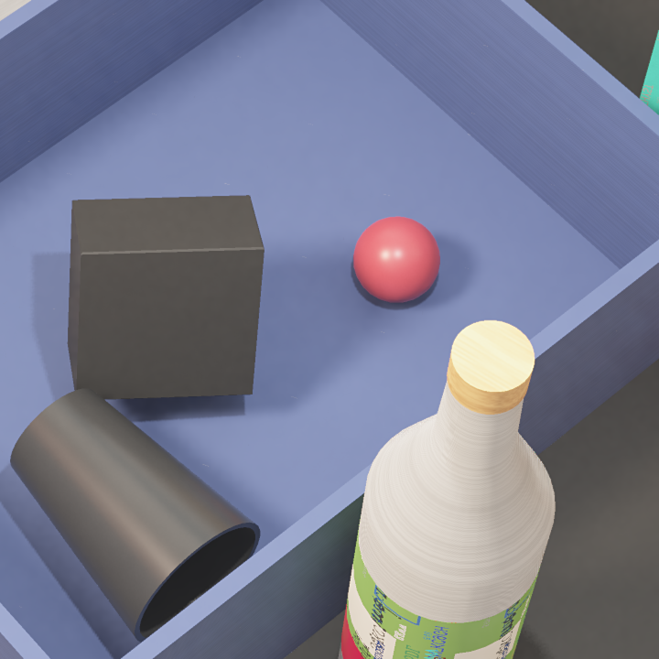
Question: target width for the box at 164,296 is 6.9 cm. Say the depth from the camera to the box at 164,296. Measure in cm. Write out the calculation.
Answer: True size: about 8.9 cm
Edges: (68, 300), (259, 295)
Apparent size = sqrt((259 - 68)^2 + (300 - 295)^2) = 191 px
Focal length: about 2610 px
Depth = focal length * true size / apparent size = 2610 * 8.9 / 191 = 121.6 cm
